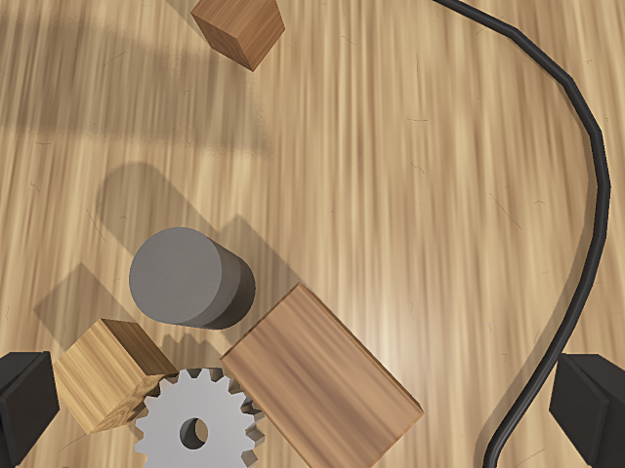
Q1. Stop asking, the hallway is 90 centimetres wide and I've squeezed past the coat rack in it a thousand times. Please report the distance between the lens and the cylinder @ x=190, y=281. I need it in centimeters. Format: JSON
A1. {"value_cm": 20.1}

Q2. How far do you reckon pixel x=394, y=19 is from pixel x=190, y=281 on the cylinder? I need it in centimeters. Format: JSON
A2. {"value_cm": 17.9}

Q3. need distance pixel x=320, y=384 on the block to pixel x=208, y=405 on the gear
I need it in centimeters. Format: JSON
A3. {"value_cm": 6.1}

